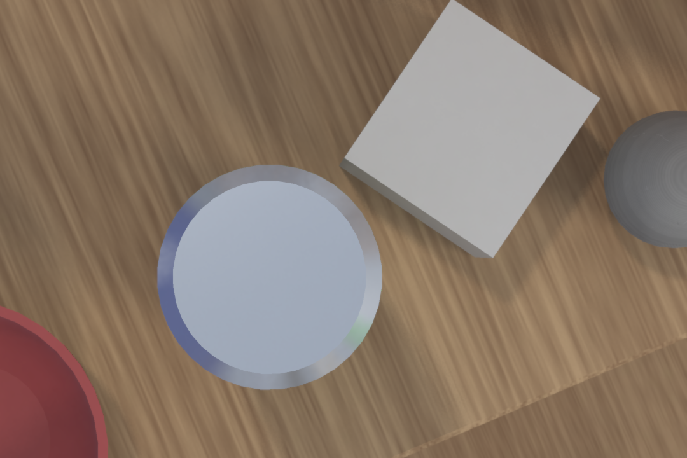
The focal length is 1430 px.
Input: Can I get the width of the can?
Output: 52 millimetres
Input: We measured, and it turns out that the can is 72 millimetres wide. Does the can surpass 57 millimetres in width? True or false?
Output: true
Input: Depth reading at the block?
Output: 586 millimetres
